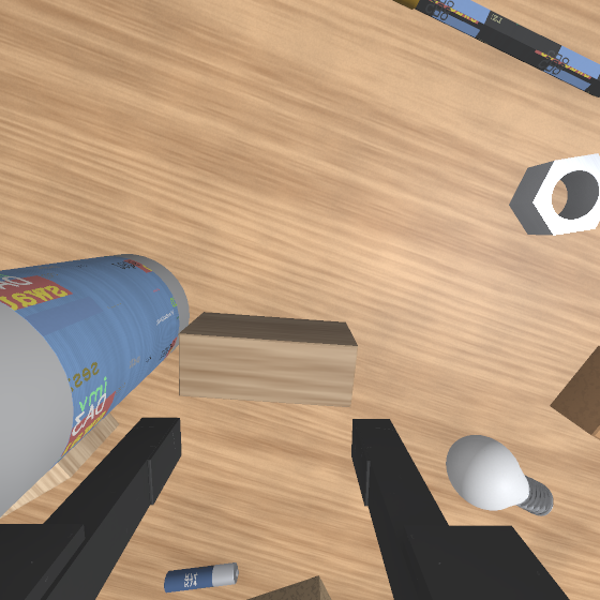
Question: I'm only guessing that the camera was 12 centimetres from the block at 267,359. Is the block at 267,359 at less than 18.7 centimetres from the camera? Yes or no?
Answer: yes

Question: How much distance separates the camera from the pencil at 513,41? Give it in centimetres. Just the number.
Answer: 13.5

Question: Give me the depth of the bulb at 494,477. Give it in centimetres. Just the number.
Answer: 15.4

